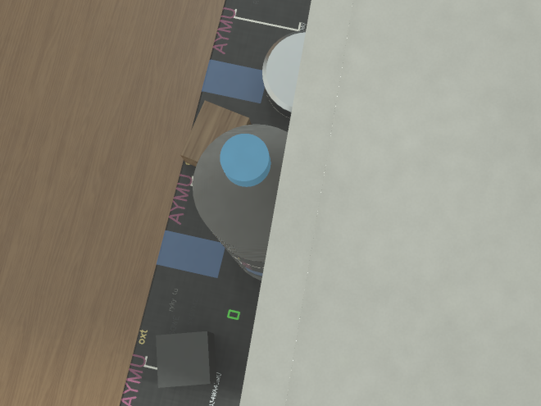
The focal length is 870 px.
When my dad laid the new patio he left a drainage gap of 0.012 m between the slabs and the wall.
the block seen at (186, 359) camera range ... 0.771 m.
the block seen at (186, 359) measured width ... 0.052 m.
